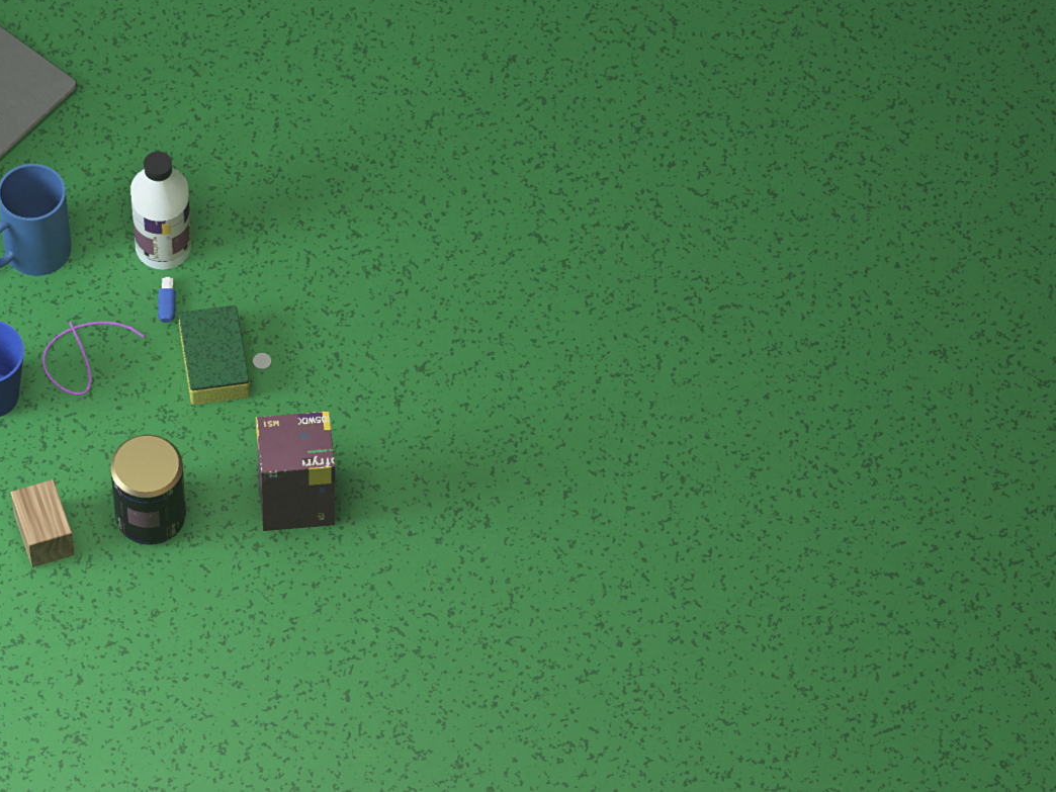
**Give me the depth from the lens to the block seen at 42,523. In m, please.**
3.69 meters.

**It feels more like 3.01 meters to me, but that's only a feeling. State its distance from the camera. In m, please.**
3.69 meters.

